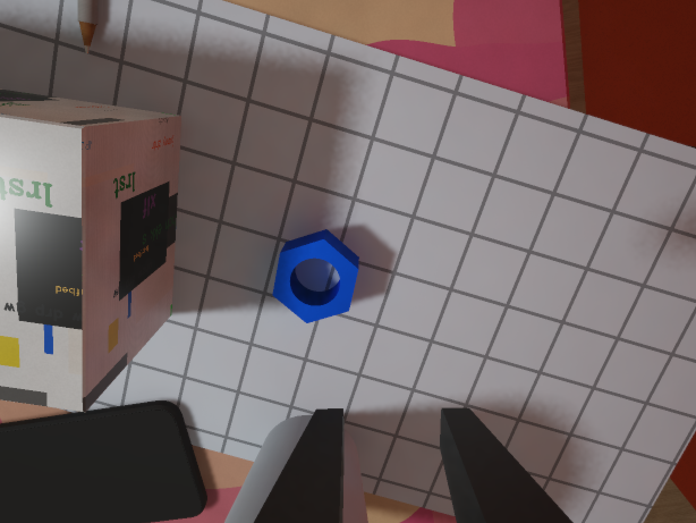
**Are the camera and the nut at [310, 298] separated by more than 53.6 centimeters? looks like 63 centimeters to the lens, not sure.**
No.

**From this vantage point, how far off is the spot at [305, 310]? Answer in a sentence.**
The range from the camera to the spot at [305, 310] is 26.5 centimeters.

